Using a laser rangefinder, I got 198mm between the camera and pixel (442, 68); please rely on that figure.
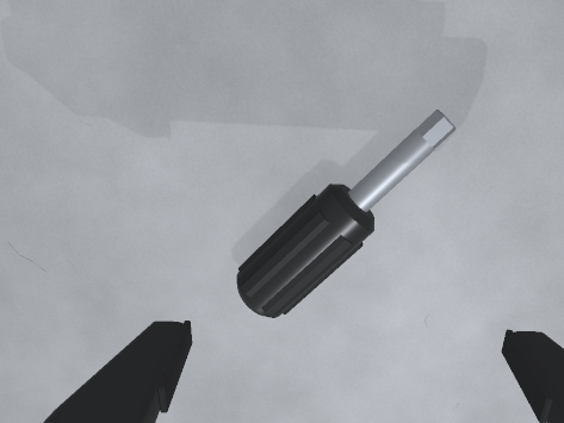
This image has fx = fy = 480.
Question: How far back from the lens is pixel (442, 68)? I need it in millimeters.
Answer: 198

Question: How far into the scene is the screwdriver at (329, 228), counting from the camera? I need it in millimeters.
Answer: 197

